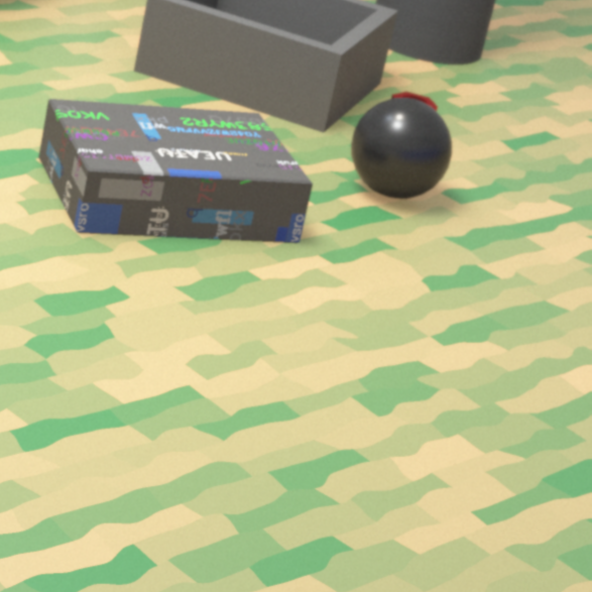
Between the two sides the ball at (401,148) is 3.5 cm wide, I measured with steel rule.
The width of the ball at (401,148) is 3.5 cm.
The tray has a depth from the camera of 79.3 cm.
